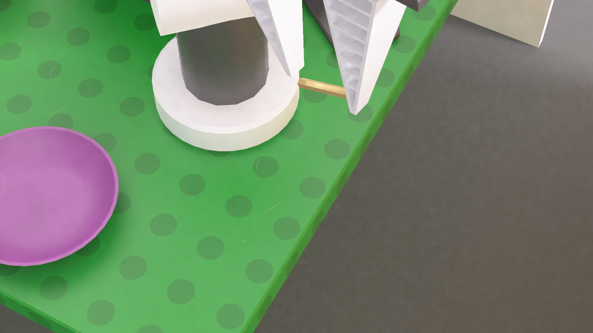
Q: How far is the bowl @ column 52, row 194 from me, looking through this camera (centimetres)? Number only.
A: 92
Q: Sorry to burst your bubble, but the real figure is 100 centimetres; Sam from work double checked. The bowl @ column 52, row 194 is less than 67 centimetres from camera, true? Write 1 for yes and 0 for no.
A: 0
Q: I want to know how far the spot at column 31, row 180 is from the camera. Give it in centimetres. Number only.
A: 101
